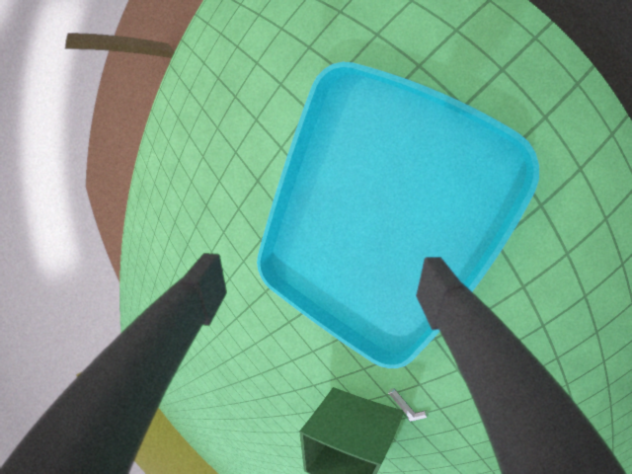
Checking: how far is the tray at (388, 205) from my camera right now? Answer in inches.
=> 6.7
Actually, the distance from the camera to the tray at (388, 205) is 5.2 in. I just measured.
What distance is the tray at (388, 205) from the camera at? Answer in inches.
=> 5.2
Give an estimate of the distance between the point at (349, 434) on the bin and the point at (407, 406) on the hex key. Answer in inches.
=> 1.9
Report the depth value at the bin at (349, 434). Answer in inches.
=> 5.8
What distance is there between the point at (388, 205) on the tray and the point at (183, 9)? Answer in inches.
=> 73.4
